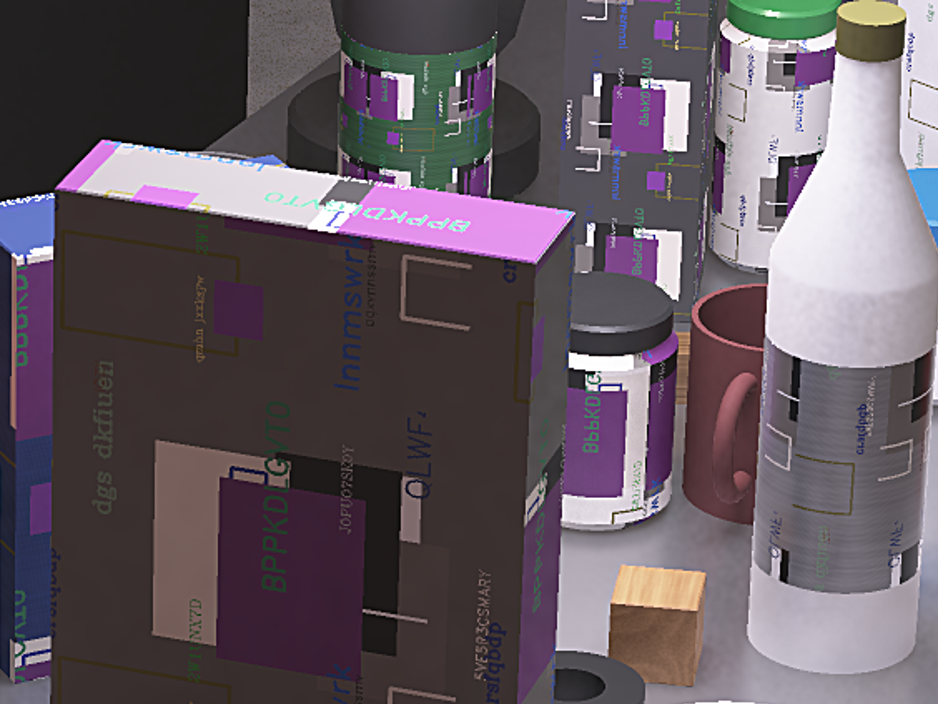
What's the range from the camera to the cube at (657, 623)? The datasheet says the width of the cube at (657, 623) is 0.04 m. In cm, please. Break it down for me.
Actual span = 4.0 cm, as given
Edges: (611, 621), (702, 629)
Span in pixels = √((702 − 611)² + (629 − 621)²) = 91 px
Focal length ≈ 6780 px
Distance from the camera = focal length × actual span / span in pixels = 6780 × 4.0 / 91 = 298.0 cm
